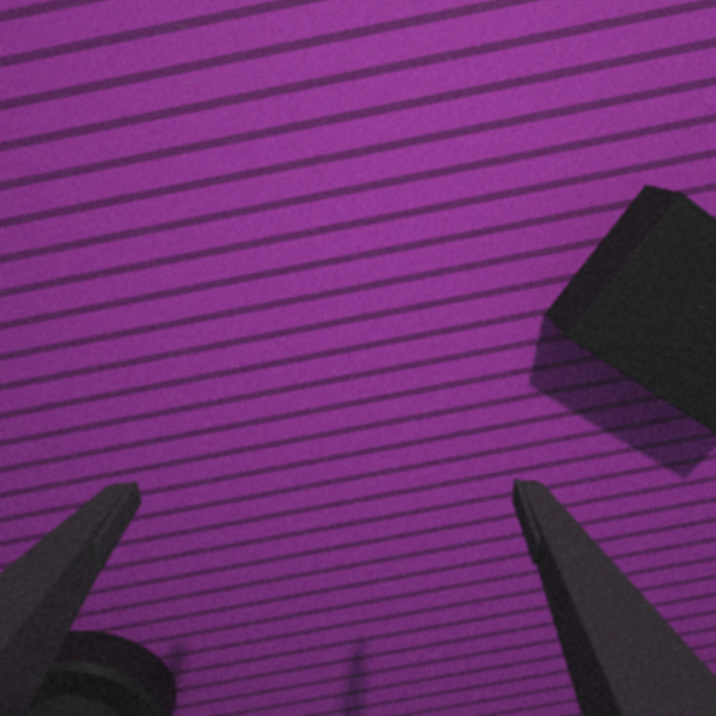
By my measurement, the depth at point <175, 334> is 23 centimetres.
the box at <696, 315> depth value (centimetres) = 19.7
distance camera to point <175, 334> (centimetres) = 23
